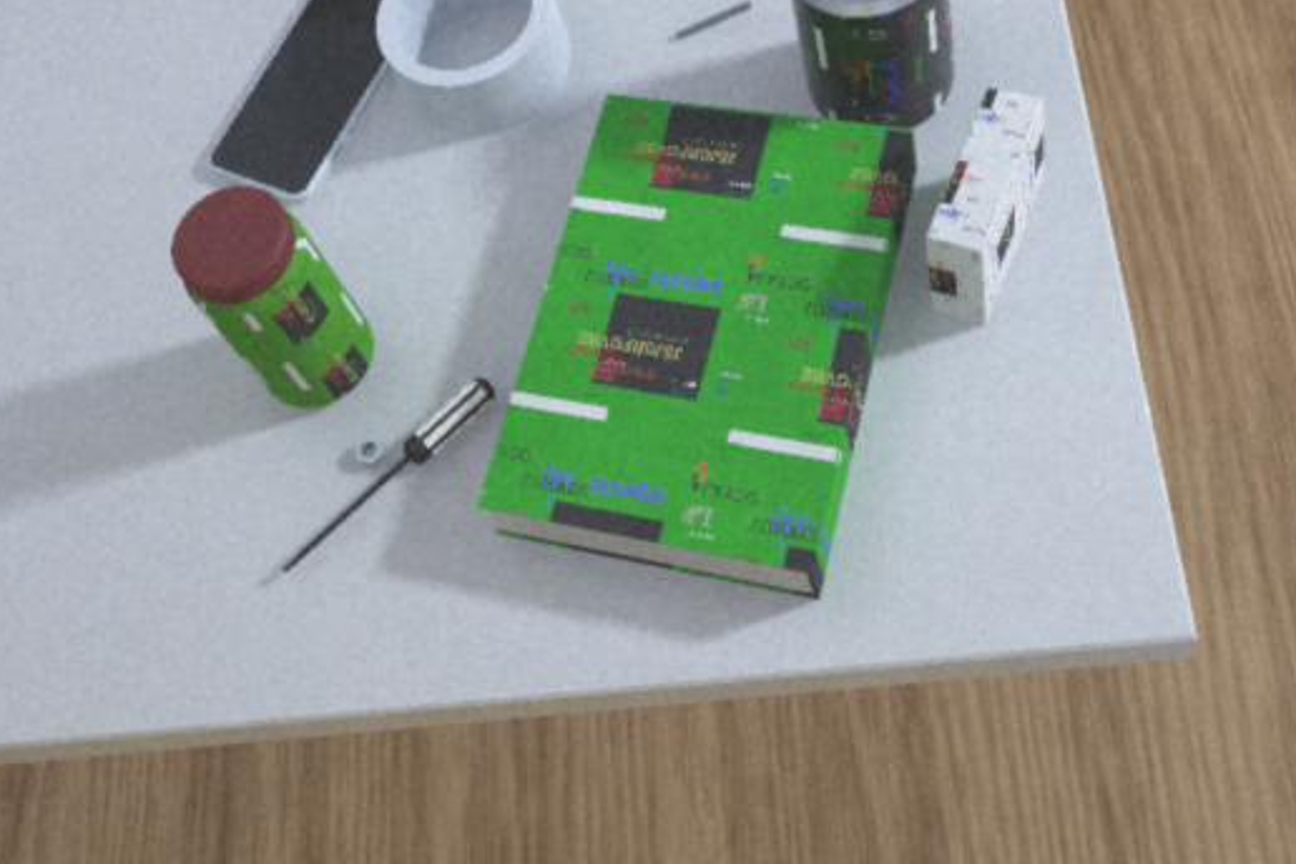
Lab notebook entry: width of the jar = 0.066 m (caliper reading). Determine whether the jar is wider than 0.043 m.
Yes.
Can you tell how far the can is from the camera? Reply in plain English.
That's 0.921 m.
